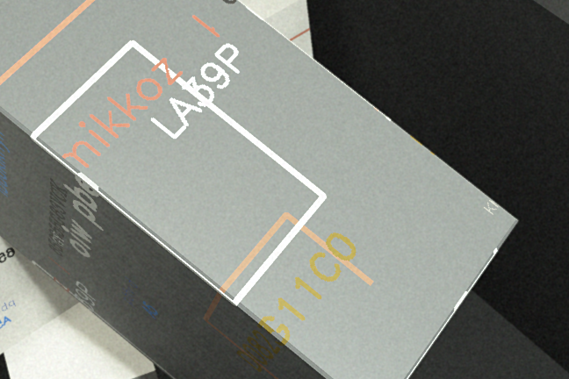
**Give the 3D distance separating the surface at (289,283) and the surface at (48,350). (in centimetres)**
The direct distance between the surface at (289,283) and the surface at (48,350) works out to 15 cm.

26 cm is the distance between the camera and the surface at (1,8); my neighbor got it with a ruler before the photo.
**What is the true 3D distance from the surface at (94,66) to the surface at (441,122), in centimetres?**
The segment joining the surface at (94,66) and the surface at (441,122) has a length of 17 cm.

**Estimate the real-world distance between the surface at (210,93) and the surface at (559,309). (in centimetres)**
Going straight from the surface at (210,93) to the surface at (559,309) covers 21 cm.

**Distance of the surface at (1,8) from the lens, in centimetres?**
The distance from the camera to the surface at (1,8) is 26 cm.

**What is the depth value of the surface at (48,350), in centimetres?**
Measured from the camera, the surface at (48,350) is 37 cm away.

